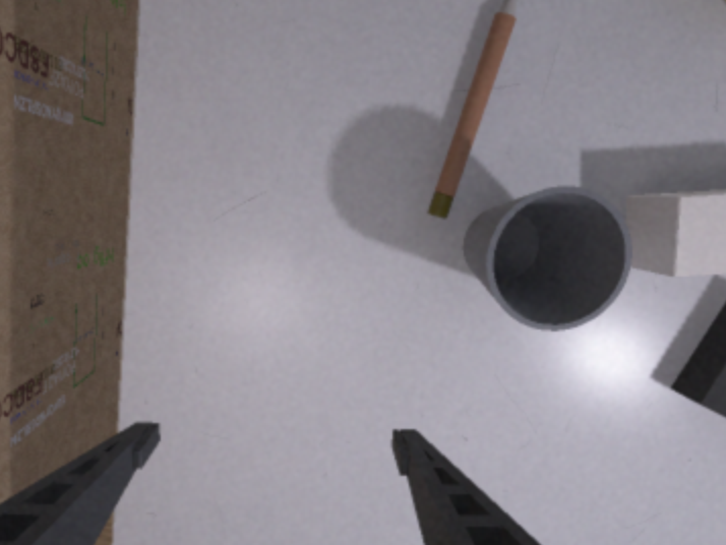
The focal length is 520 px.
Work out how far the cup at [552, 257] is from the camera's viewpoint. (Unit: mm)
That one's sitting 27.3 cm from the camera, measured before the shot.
273 mm
